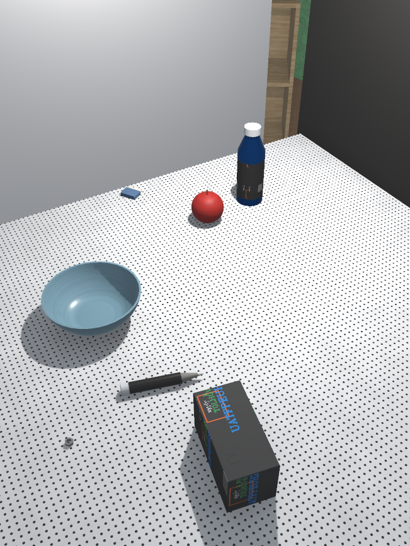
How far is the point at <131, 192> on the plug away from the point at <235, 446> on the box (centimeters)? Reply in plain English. Looks like 64.1 centimeters.
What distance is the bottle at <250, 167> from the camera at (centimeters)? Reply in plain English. Depth: 105 centimeters.
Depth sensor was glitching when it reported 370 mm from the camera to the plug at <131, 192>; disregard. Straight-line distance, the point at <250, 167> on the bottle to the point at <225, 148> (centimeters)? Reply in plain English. About 43.7 centimeters apart.
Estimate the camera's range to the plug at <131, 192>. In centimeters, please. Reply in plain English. Somewhere near 113.2 centimeters.
